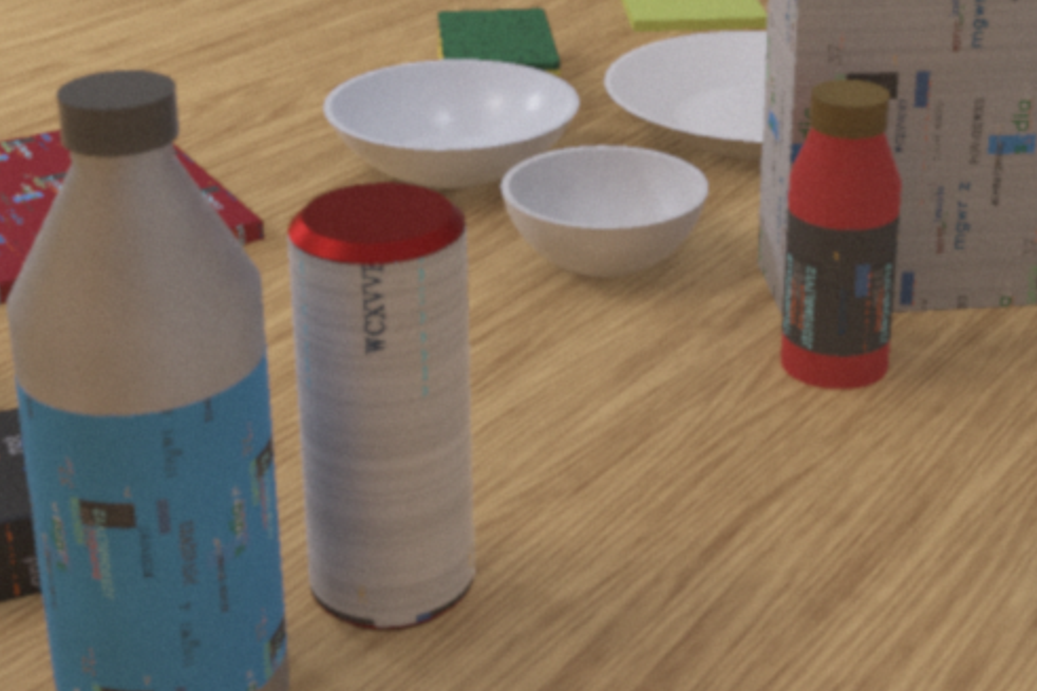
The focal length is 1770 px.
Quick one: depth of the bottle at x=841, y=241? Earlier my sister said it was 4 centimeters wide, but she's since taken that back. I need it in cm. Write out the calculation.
True size ≈ 4.2 cm
Edge pixels: (786, 232), (895, 238)
Size in the image = sqrt((895 - 786)^2 + (238 - 232)^2) = 109 px
Depth = focal length * true size / size in the image = 1770 * 4.2 / 109 = 68.2 cm
